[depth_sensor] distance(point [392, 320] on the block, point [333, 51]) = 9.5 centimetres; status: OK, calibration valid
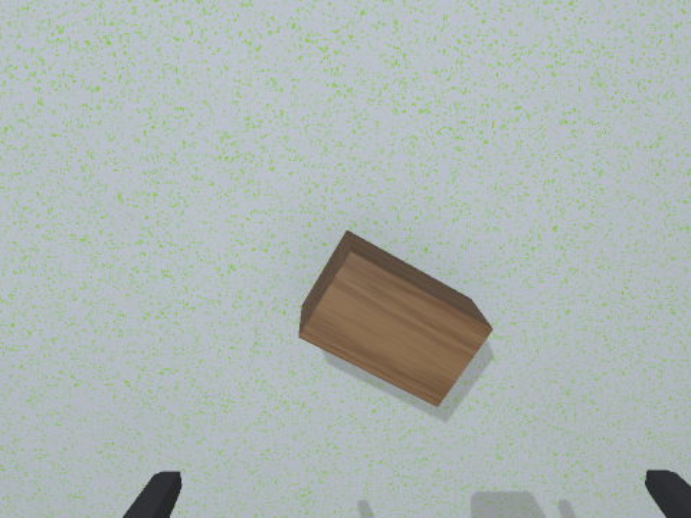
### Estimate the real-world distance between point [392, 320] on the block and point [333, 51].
9.5 centimetres

